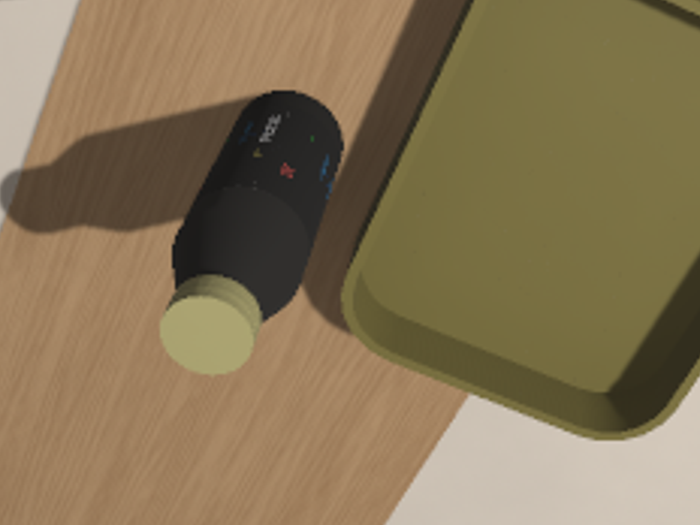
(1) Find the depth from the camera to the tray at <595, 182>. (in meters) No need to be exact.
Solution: 0.5 m
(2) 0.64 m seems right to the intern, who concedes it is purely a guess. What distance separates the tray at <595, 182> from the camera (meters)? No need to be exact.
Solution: 0.5 m
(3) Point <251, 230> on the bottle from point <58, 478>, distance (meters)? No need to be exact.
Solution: 0.28 m
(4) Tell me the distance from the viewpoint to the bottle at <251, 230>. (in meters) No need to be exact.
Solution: 0.41 m
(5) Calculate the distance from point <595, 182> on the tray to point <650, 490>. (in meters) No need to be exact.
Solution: 0.18 m
